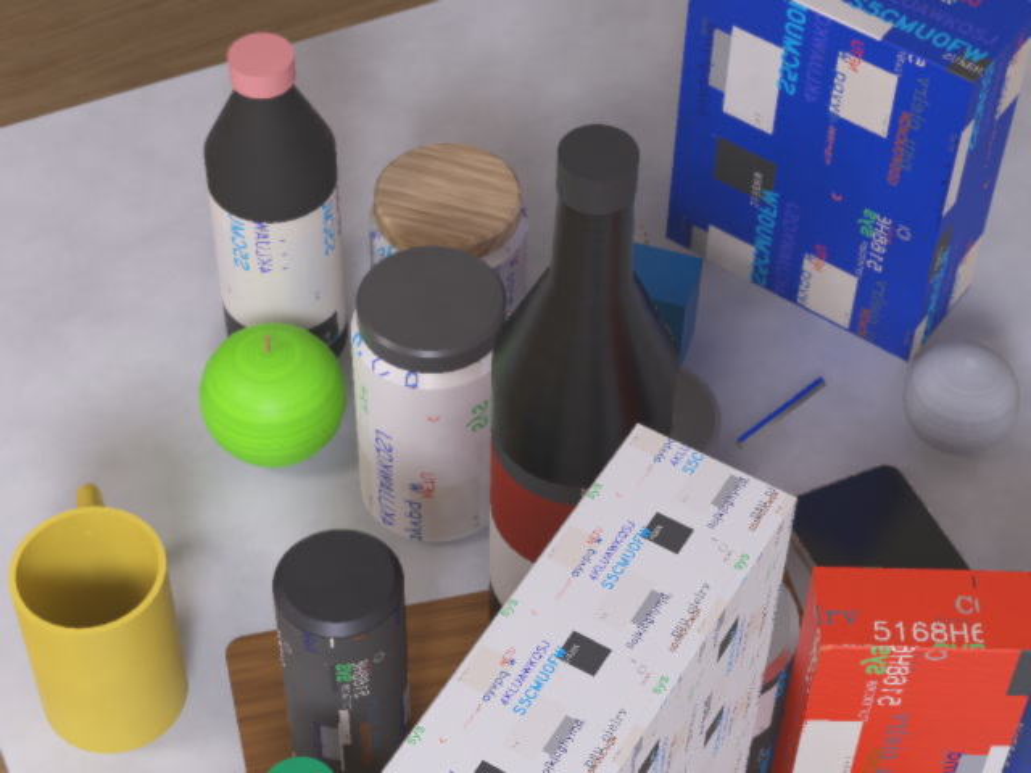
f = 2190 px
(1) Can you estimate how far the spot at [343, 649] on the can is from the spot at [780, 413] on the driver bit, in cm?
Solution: Roughly 32.1 centimetres.
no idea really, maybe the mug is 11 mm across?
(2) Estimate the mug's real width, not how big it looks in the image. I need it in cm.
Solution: 6.3 centimetres, roughly.
